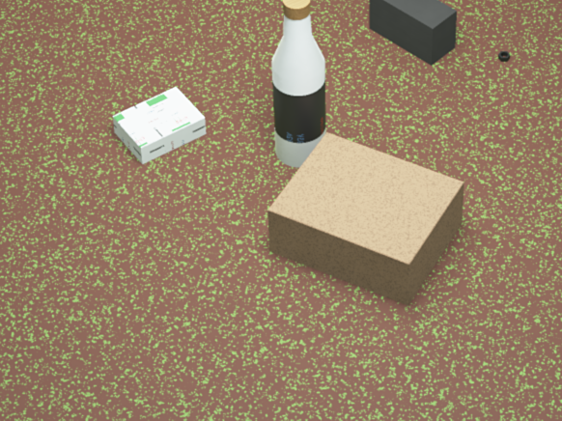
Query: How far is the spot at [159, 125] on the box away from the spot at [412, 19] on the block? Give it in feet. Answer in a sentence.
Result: I'd say 1.1 ft.
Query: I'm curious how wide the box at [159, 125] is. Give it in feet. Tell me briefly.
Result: 0.3 ft, roughly.
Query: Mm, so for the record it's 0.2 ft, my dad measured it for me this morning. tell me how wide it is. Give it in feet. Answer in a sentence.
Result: The answer is 0.2 ft.
